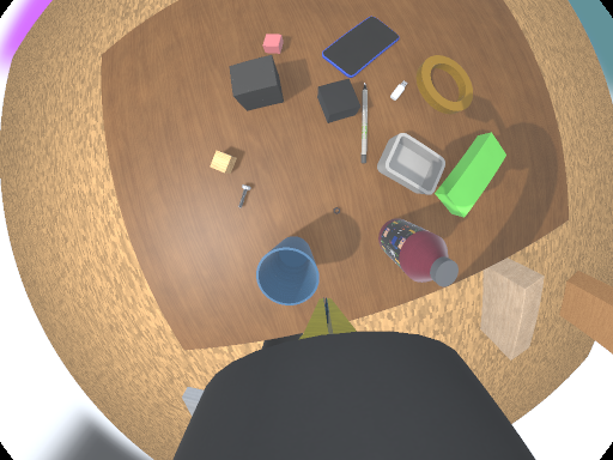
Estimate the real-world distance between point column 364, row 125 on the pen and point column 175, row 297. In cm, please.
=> Approximately 47.9 centimetres
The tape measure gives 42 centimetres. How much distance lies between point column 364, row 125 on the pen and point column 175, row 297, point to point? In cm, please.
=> 42 centimetres
